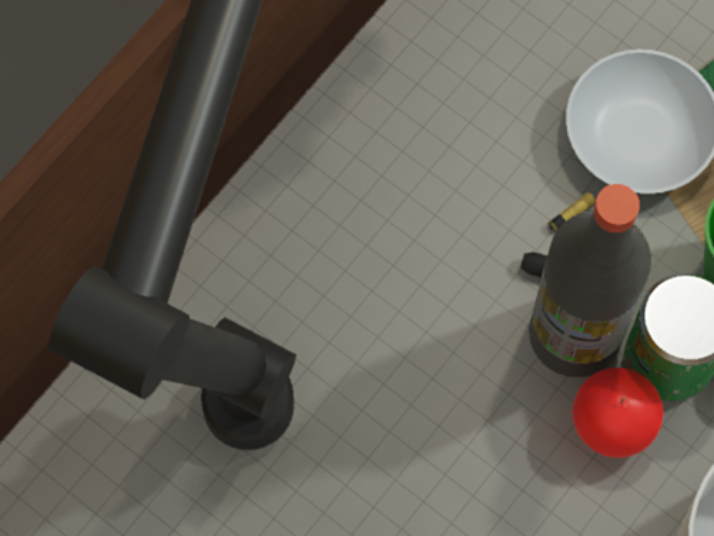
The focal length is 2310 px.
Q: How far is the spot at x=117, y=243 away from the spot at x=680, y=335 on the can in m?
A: 0.58 m.
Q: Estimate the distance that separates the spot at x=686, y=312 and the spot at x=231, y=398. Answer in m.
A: 0.35 m.
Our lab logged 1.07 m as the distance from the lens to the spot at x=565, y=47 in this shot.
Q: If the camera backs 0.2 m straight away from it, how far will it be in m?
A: 1.27 m.
